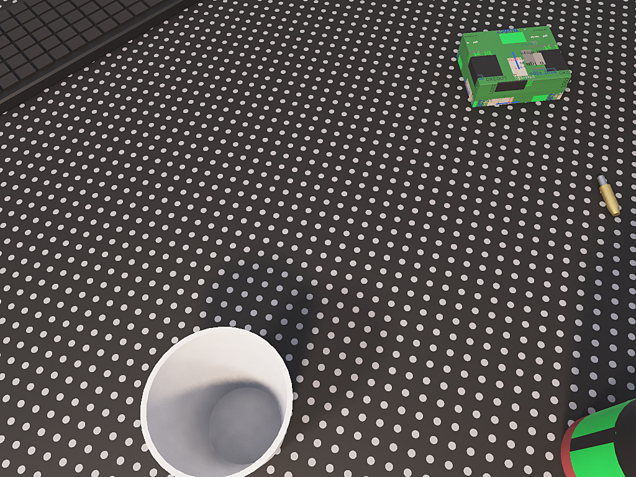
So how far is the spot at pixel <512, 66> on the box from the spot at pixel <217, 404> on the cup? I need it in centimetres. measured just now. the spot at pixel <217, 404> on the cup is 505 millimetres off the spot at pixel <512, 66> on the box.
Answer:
50.5
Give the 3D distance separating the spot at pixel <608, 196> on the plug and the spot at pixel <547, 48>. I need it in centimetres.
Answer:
20.3
